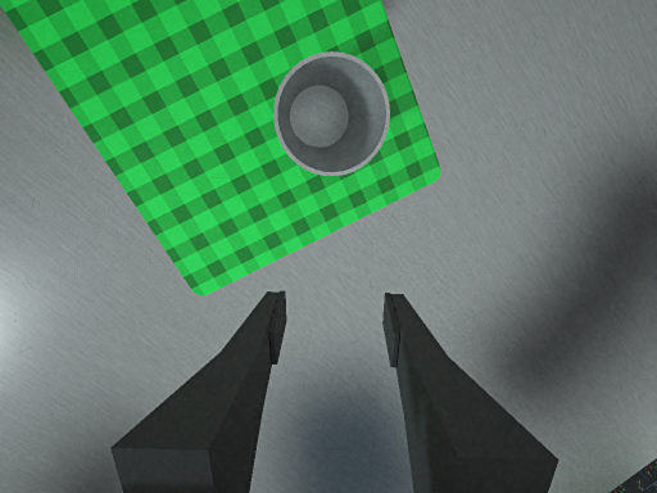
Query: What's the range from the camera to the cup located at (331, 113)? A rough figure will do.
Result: Approximately 37 cm.
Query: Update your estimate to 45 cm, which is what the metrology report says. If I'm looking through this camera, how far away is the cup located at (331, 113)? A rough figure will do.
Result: 45 cm from the camera.
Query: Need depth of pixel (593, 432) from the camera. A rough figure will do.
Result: It's 69 cm away.
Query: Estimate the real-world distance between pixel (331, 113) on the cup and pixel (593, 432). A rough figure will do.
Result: Straight line: 71 cm.
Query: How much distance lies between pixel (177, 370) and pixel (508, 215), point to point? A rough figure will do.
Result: Straight line: 50 cm.
